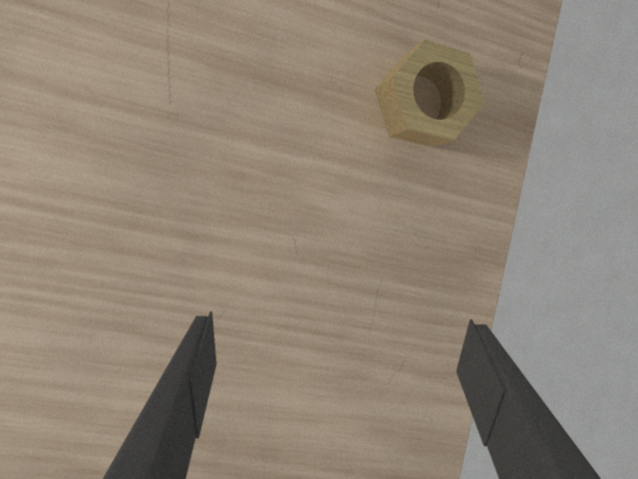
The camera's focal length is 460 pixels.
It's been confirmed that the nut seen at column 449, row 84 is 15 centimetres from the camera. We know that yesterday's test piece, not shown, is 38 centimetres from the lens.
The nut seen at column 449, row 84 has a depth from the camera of 15 centimetres.
